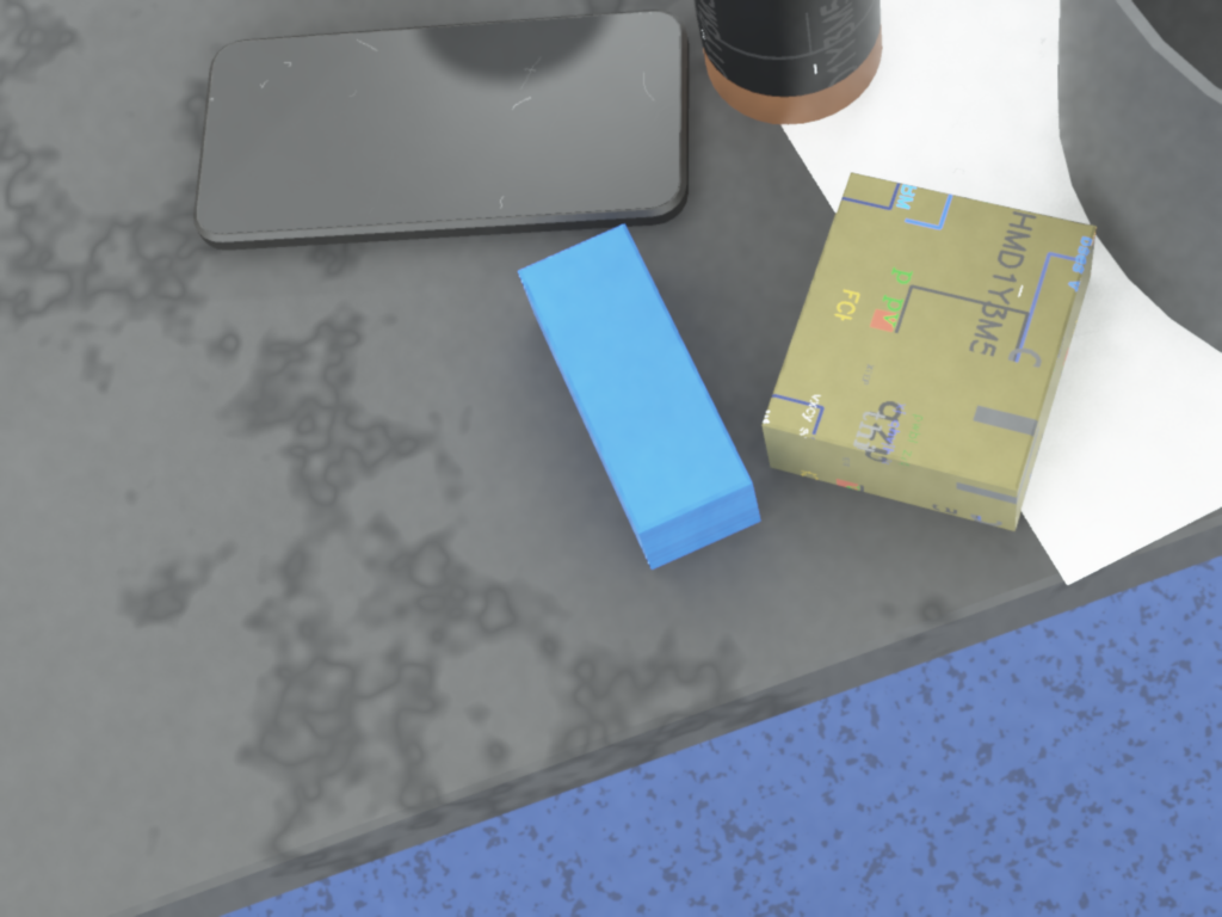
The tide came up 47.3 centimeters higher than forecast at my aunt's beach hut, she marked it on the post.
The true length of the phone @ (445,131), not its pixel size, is 14.9 centimeters.
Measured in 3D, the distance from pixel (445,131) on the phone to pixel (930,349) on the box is 16.8 centimeters.
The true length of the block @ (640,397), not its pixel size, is 9.1 centimeters.
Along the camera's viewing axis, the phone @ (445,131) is 64.1 centimeters out.
